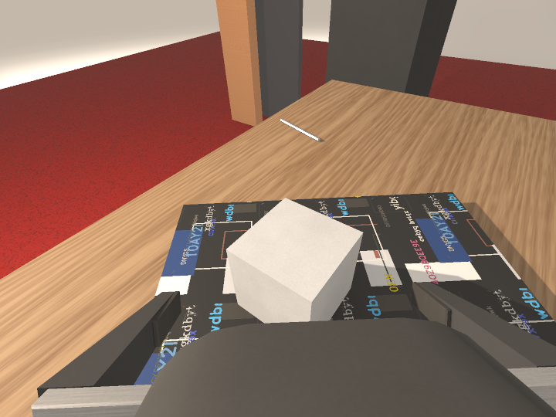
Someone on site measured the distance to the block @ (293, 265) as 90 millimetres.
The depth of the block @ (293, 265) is 90 millimetres.
